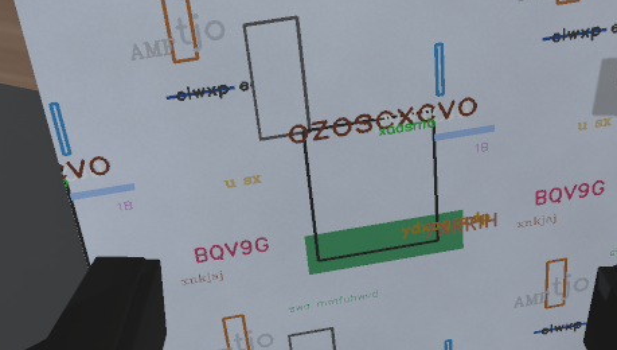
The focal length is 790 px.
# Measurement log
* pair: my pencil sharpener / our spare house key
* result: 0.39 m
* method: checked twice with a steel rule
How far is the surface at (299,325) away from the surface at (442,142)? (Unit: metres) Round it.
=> Around 0.07 m
